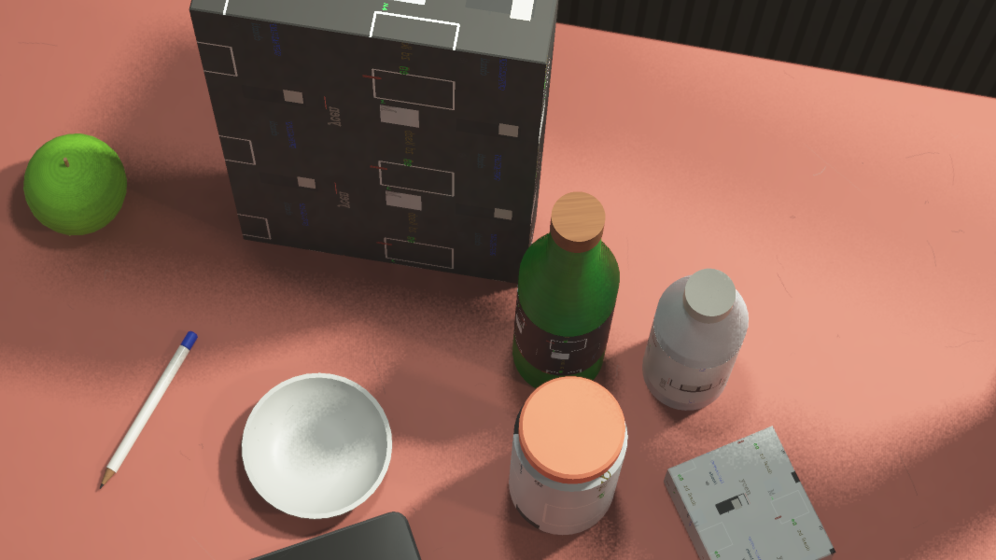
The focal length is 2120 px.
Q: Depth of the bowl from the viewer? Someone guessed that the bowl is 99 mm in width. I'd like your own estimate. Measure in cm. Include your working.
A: Real span ≈ 9.5 cm
Endpoints: (242, 446), (391, 446)
Span in pixels = 391 - 242 = 149 px
Depth = focal length × real span / span in pixels = 2120 × 9.5 / 149 = 135.2 cm
